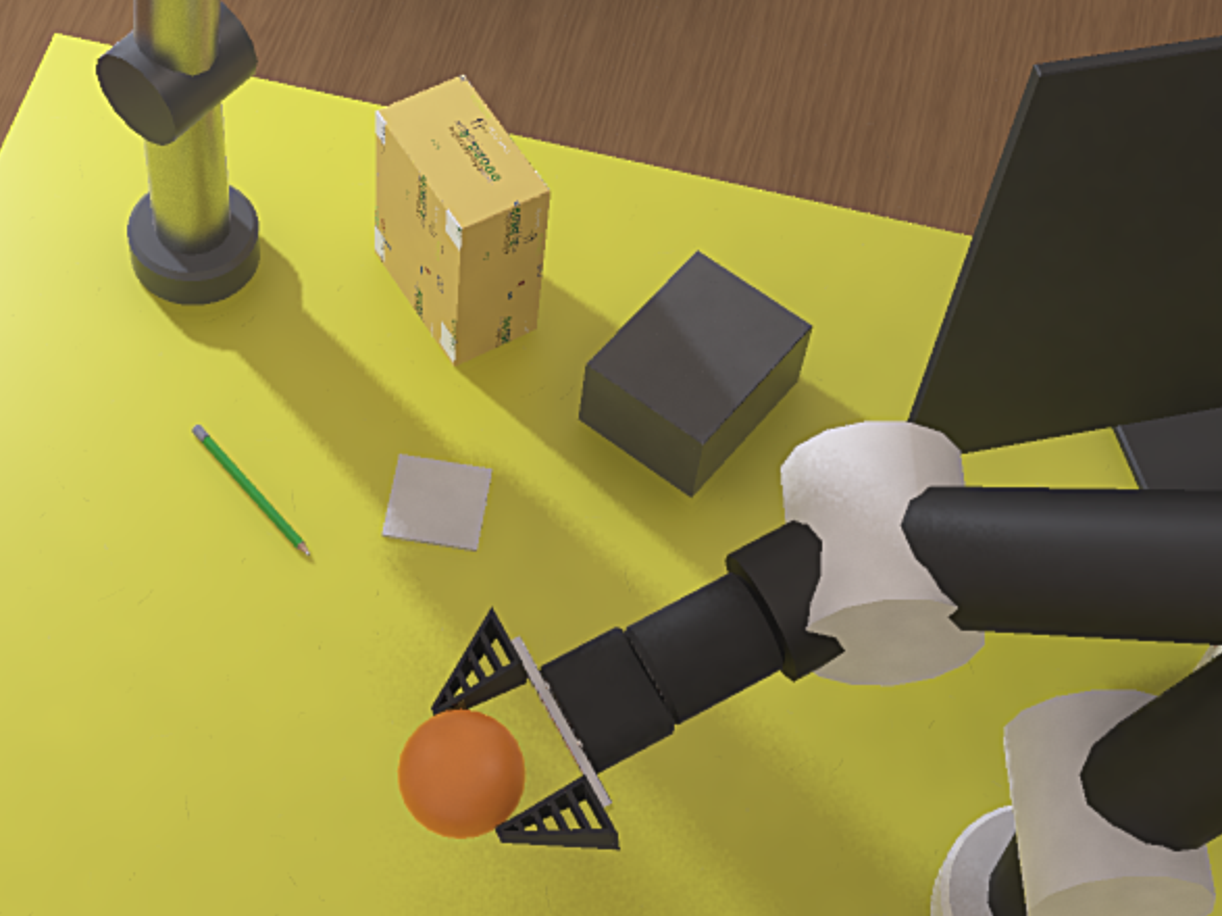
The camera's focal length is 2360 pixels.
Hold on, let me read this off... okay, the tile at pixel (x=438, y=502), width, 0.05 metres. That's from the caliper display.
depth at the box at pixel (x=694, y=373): 1.28 metres
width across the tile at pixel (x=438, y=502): 0.05 metres
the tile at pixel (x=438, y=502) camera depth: 1.29 metres
